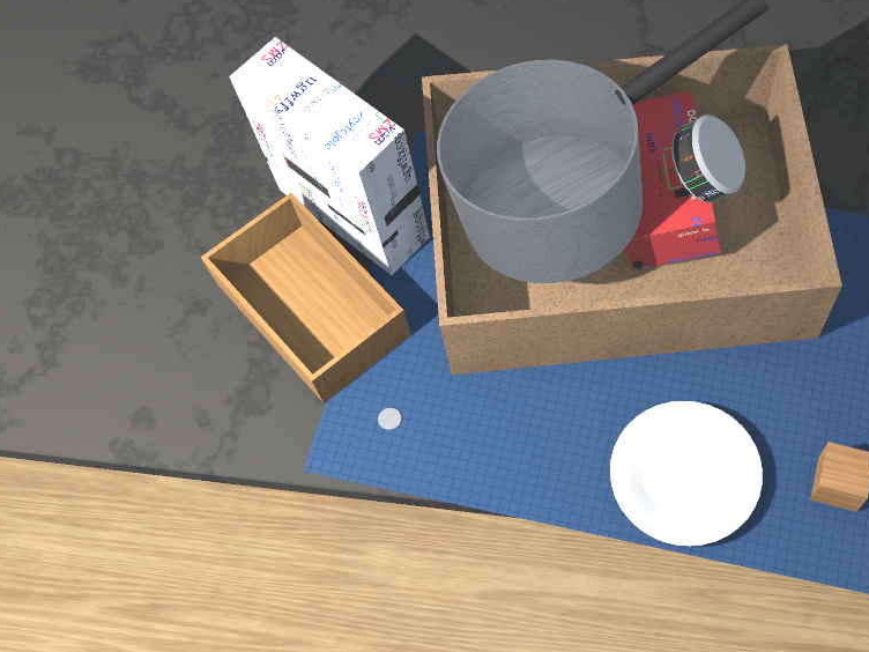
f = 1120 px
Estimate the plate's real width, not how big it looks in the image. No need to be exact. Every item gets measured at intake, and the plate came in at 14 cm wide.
14 cm
